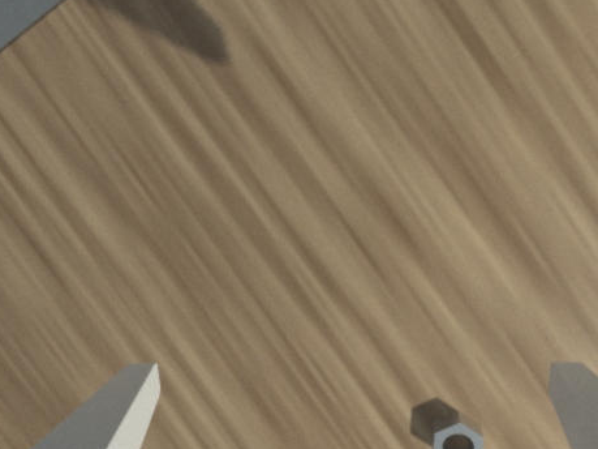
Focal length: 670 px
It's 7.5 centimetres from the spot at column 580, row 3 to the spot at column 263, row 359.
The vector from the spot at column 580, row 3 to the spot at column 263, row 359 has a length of 7.5 centimetres.
